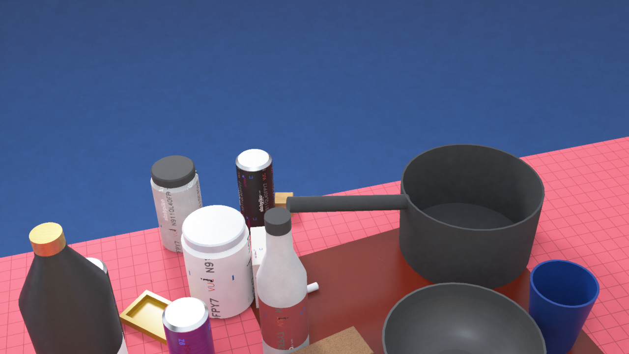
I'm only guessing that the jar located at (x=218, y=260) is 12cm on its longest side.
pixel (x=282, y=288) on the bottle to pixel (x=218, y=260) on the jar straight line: 12cm
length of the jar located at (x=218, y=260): 15cm
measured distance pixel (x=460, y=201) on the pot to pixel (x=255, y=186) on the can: 34cm
